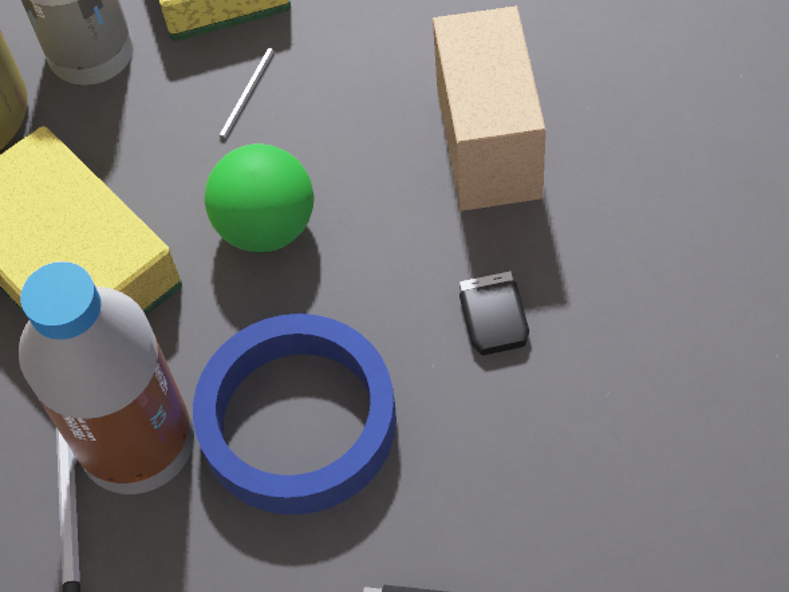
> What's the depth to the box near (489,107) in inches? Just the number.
31.1
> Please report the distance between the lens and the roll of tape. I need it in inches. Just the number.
30.8
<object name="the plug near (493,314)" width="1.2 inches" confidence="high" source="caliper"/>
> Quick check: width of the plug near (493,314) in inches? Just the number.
1.2
